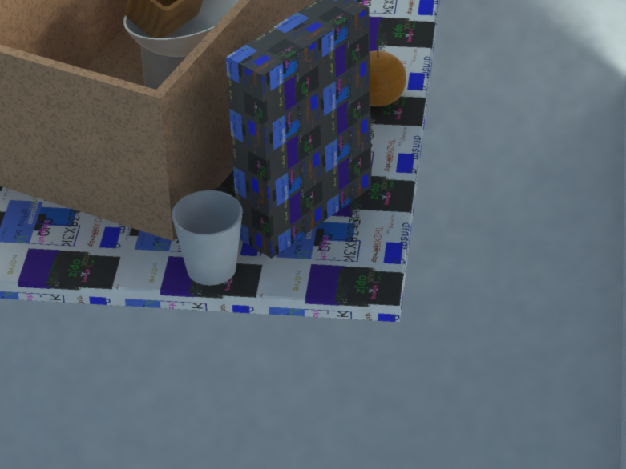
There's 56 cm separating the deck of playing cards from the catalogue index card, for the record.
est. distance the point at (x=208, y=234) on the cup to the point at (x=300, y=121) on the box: 17 cm.
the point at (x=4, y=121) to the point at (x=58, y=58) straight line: 22 cm.
